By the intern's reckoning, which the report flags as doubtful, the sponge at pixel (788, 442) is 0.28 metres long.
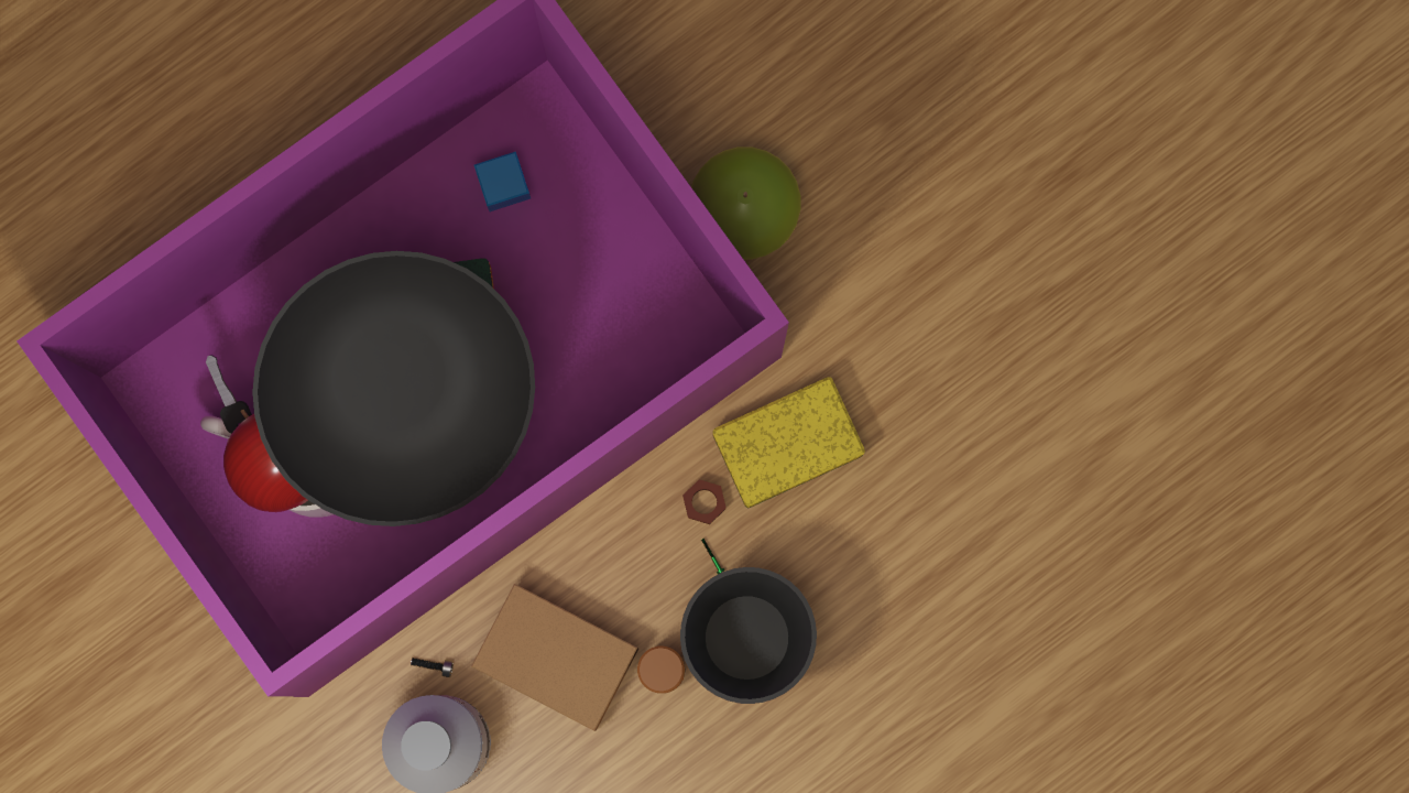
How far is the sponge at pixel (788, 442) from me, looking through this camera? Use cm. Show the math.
Real size ≈ 8.5 cm
Edges: (729, 469), (848, 415)
Apparent size = √((848 − 729)² + (469 − 415)²) = 131 px
Focal length ≈ 3600 px
Depth = focal length × real size ÷ apparent size = 3600 × 8.5 ÷ 131 = 233.6 cm
